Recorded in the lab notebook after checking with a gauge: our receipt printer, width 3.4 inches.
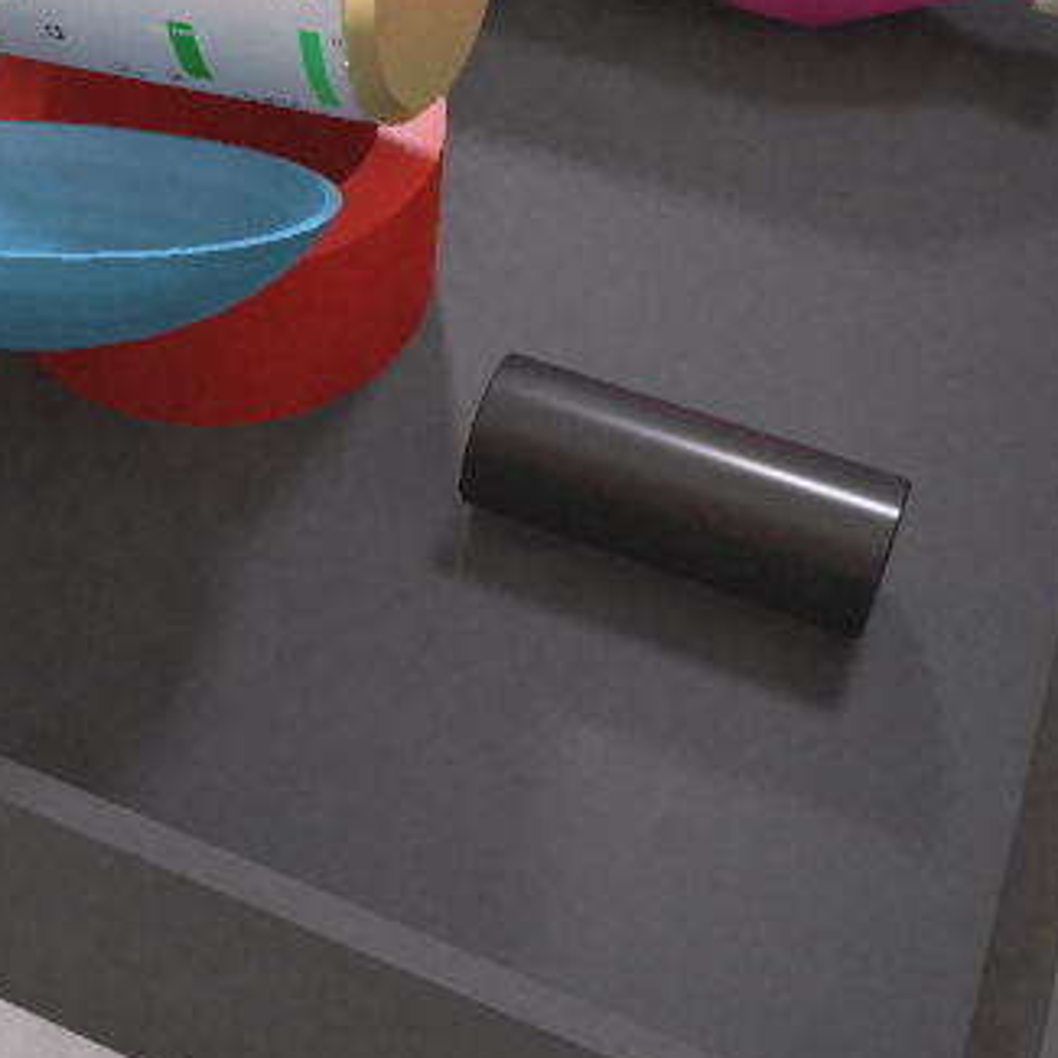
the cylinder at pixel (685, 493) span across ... 1.3 inches
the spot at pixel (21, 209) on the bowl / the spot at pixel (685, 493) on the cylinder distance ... 5.8 inches
